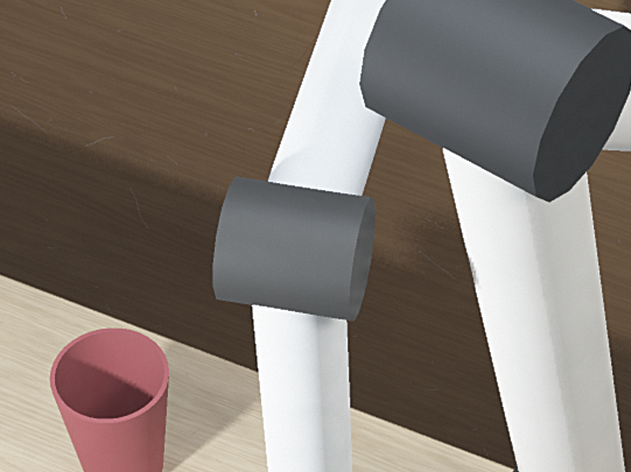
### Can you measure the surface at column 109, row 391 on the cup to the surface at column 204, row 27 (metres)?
0.424

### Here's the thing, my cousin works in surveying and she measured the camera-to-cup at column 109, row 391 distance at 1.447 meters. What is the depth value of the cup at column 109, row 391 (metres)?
1.447

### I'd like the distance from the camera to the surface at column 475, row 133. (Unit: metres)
0.864

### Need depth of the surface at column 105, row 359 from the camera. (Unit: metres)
1.427

